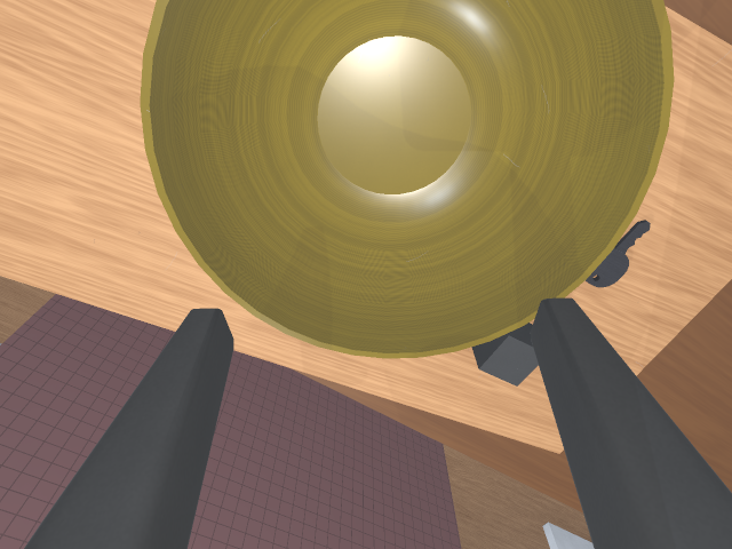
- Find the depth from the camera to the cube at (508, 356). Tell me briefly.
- Around 255 millimetres.
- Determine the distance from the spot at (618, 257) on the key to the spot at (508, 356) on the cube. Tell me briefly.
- Looks like 81 millimetres.
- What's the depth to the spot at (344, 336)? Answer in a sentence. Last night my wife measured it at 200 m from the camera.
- About 205 millimetres, going by the photo. Is 200 m a typo?
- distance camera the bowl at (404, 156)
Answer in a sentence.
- That's 222 millimetres.
